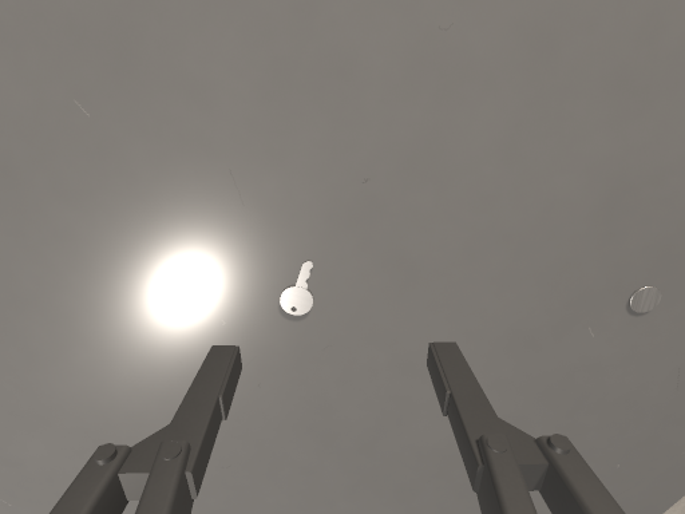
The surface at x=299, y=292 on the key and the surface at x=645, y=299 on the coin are 24.1 cm apart.
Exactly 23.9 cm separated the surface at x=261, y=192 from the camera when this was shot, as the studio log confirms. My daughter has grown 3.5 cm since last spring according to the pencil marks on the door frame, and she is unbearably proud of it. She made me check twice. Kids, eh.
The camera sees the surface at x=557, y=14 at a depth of 20.4 cm.
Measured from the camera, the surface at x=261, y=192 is 23.9 cm away.
